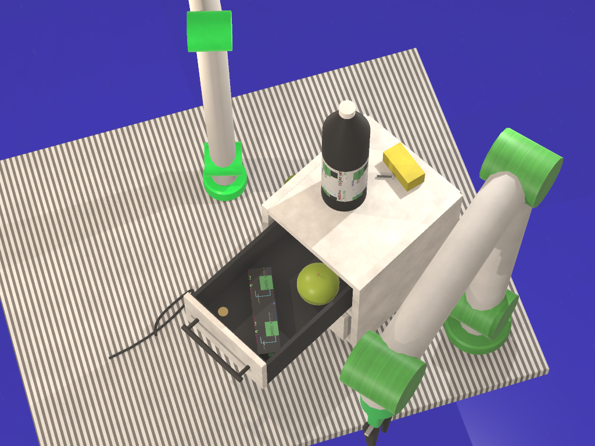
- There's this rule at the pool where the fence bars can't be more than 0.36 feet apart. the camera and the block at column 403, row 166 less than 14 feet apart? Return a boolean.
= True
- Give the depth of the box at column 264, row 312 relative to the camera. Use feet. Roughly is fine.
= 12
